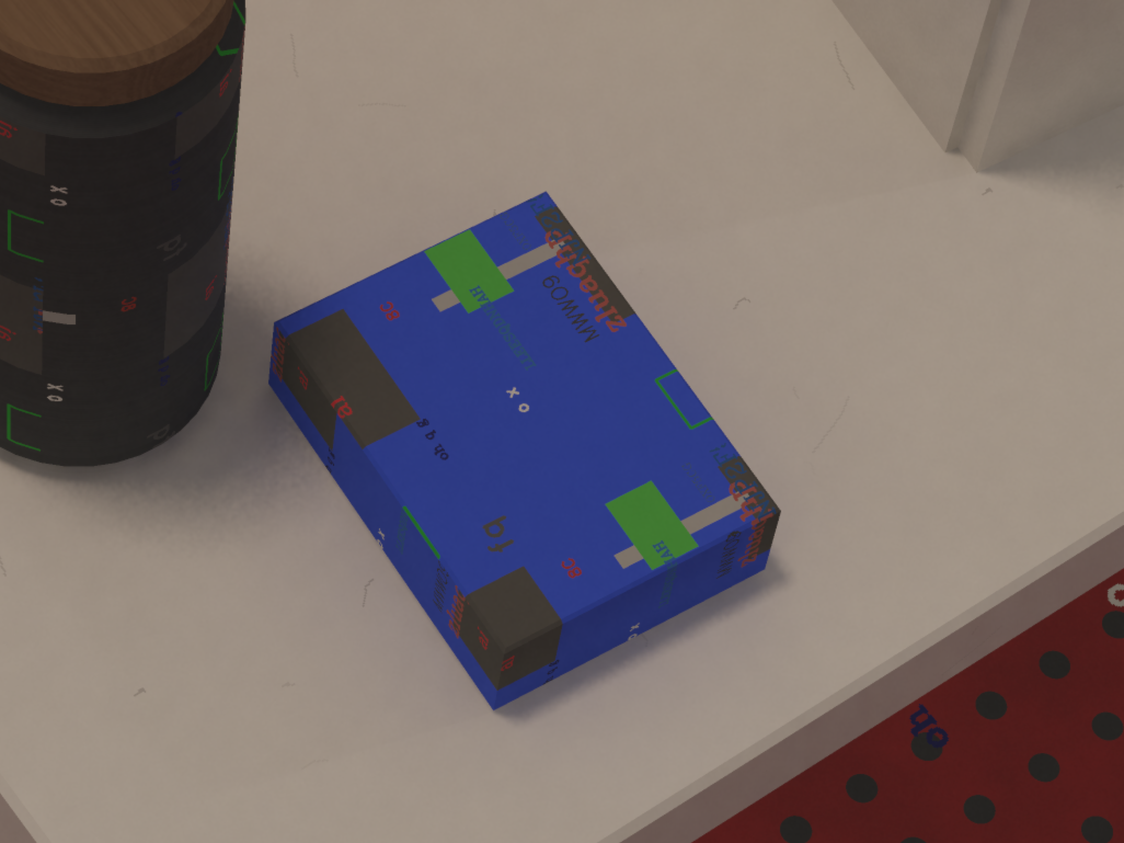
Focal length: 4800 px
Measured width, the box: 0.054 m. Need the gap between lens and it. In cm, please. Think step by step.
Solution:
Real size = 5.4 cm, as given
Opposite edges: (378, 543), (661, 348)
Size in pixels = sqrt((661 - 378)**2 + (543 - 348)**2) = 344 px
Distance = focal length * real size / size in pixels = 4800 * 5.4 / 344 = 75.3 cm
